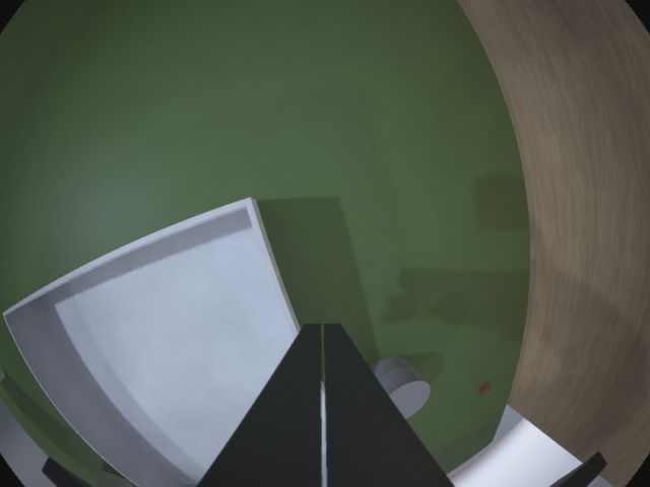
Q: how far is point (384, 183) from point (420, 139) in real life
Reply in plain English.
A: The segment joining point (420, 139) and point (384, 183) has a length of 50mm.
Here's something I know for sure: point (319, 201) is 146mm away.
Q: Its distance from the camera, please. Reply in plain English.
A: The camera sees point (319, 201) at a depth of 146mm.
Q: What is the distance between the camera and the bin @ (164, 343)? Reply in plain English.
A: Seen from the camera, the bin @ (164, 343) lies at a depth of 131mm.
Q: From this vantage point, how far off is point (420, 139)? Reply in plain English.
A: Seen from the camera, point (420, 139) lies at a depth of 156mm.
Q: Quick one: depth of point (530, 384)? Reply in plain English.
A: The camera is separated from point (530, 384) by 318mm.
